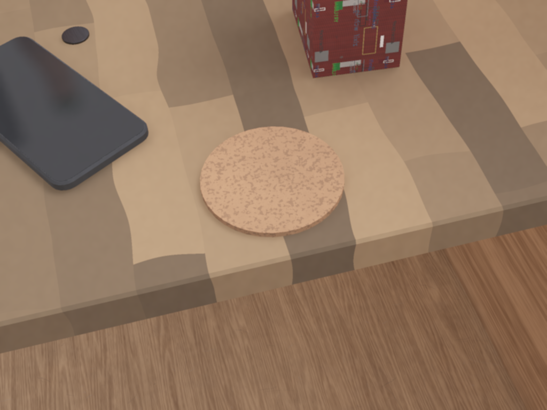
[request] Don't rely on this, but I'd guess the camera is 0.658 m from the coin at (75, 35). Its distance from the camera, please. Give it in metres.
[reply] 0.567 m
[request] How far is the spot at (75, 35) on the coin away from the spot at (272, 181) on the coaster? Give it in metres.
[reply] 0.221 m
